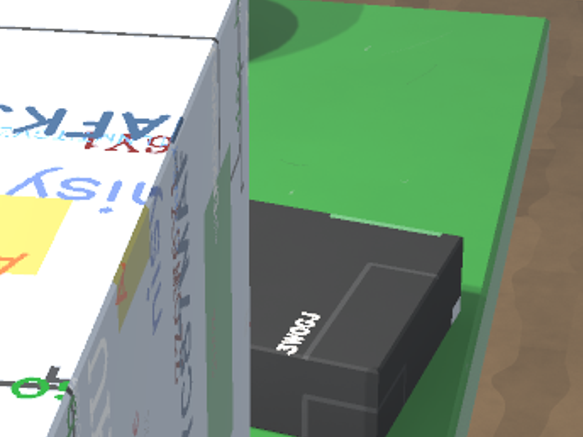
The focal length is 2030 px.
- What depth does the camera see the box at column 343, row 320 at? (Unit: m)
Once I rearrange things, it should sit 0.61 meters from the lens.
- Approximately 0.581 meters
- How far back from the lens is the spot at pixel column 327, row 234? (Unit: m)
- Approximately 0.627 meters
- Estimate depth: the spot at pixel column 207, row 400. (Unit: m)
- Approximately 0.447 meters
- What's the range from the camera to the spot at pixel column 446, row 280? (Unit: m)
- Approximately 0.615 meters
